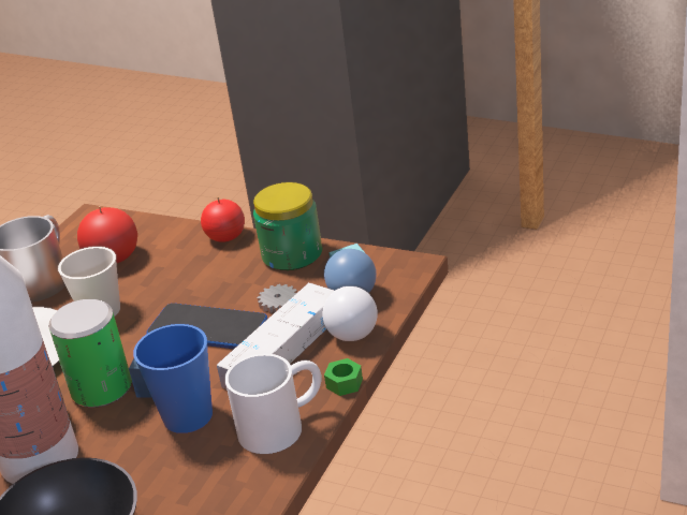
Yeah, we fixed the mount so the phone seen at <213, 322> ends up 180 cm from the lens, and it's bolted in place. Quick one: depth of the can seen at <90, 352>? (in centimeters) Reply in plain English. 161.1 cm.
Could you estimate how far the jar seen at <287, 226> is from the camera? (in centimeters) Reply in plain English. 186.3 cm from the camera.
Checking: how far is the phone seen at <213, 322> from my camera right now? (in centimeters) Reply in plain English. The camera is 180 cm from the phone seen at <213, 322>.
